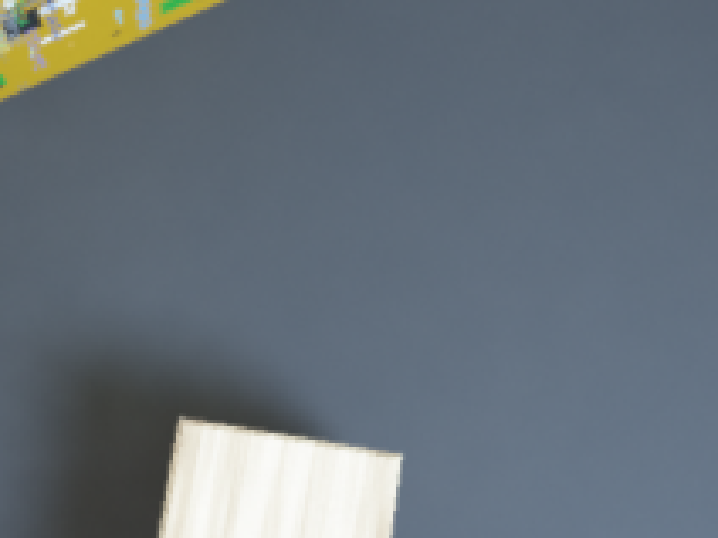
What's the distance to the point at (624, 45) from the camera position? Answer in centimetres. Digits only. 34.5
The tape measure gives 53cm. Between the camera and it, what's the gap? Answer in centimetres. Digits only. 53
